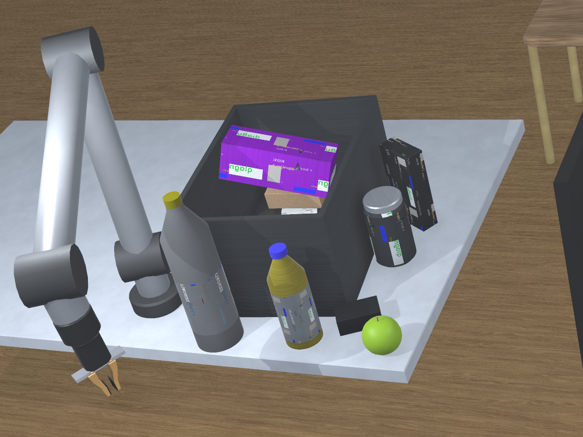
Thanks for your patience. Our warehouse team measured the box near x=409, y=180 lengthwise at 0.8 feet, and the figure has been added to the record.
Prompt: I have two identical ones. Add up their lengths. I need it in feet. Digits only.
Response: 1.6

